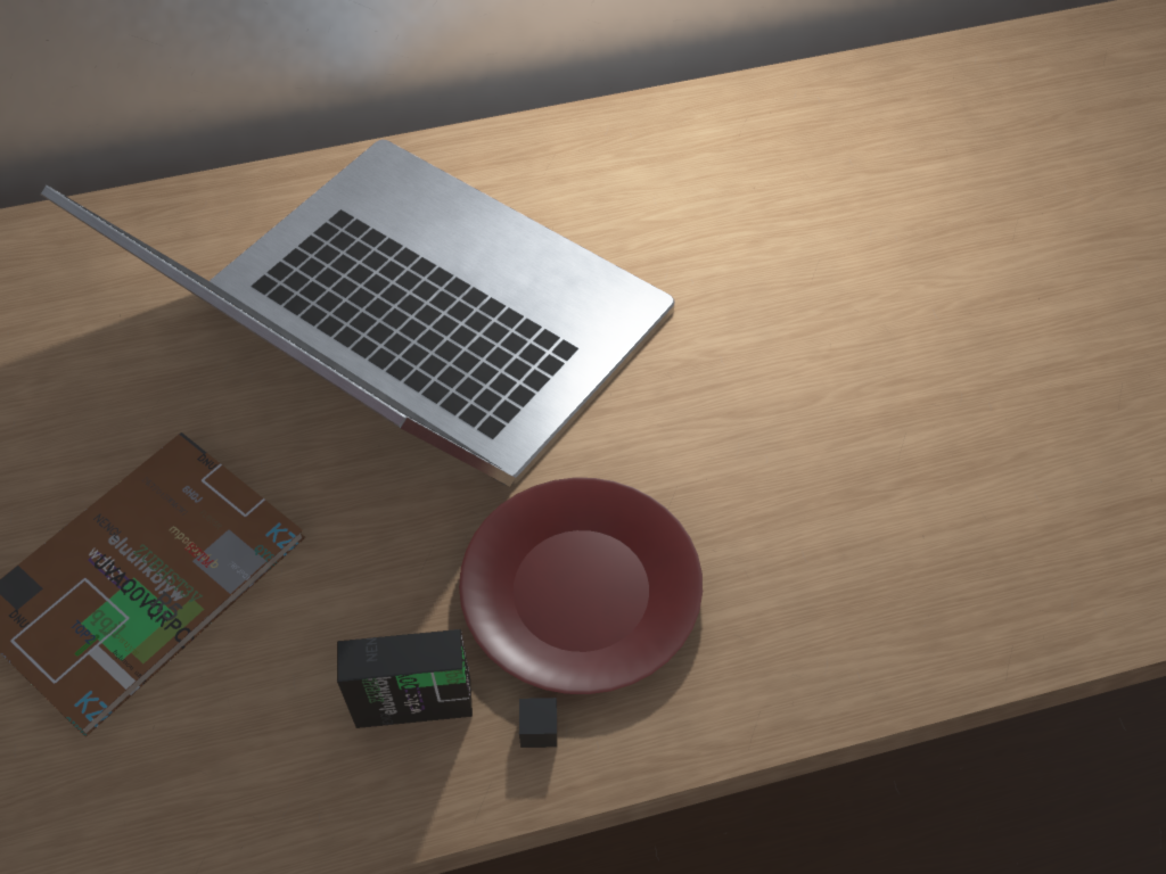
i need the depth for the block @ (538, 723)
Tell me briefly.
Somewhere near 835 millimeters.
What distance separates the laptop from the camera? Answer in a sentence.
The depth is 1054 millimeters.
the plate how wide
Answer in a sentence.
I'd estimate 173 millimeters.
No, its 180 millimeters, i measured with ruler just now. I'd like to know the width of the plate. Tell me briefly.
180 millimeters wide.
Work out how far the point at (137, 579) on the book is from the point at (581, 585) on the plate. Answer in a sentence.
It comes to 334 millimeters.
